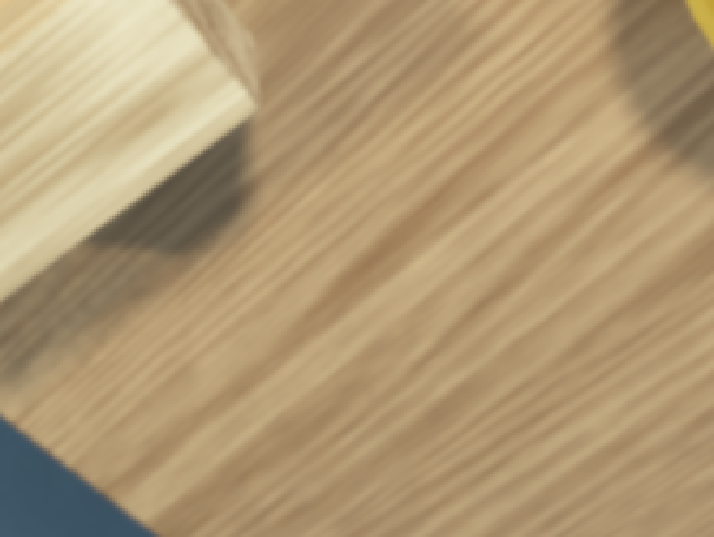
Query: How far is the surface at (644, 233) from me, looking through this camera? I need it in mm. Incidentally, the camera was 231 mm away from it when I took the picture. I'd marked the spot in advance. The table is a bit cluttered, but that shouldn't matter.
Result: 231 mm
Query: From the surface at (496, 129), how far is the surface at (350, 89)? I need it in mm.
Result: 25 mm
